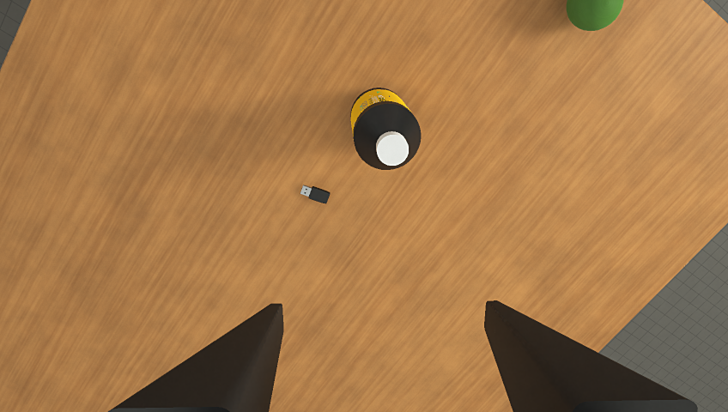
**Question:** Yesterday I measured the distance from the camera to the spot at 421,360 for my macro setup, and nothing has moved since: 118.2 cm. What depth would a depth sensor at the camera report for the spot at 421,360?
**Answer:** 118.2 cm

